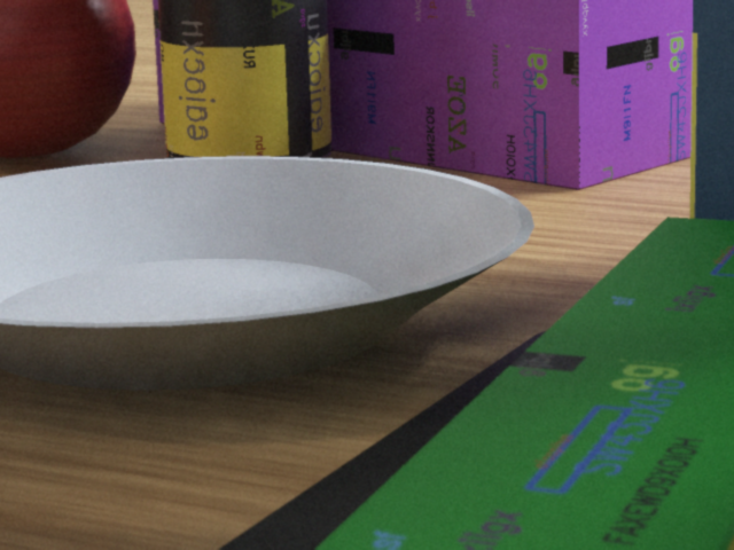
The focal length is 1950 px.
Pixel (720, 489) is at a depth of 246 millimeters.
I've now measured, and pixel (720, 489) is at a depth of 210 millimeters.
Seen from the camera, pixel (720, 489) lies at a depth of 210 millimeters.
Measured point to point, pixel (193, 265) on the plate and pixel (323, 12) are 124 millimeters apart.
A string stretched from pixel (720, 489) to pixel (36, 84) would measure 351 millimeters.
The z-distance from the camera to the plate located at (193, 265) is 423 millimeters.
